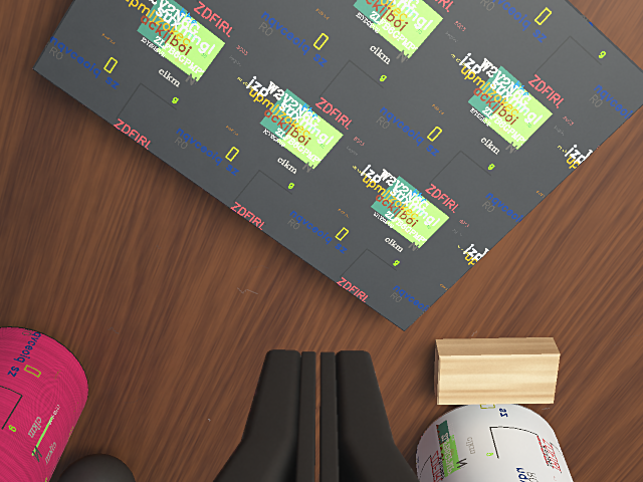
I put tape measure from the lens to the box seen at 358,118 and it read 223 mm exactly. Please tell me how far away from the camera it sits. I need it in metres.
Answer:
0.223 m
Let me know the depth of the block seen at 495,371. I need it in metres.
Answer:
approx. 0.274 m
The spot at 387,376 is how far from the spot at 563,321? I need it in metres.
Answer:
approx. 0.072 m
